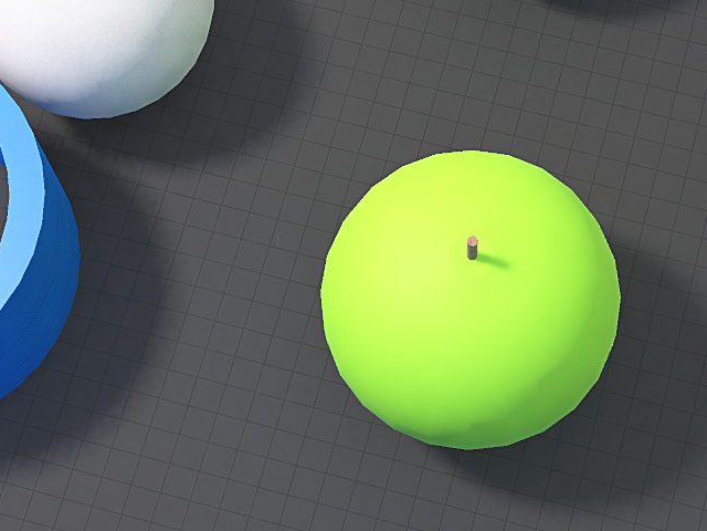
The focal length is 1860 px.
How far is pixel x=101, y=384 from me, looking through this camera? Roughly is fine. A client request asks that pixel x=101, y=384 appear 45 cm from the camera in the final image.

Approx. 50 cm.

